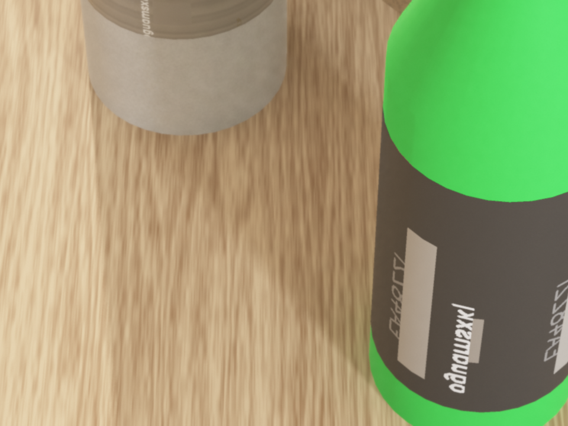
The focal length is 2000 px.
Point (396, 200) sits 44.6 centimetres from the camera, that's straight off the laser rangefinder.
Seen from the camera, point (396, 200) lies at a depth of 44.6 centimetres.
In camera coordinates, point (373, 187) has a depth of 55.1 centimetres.
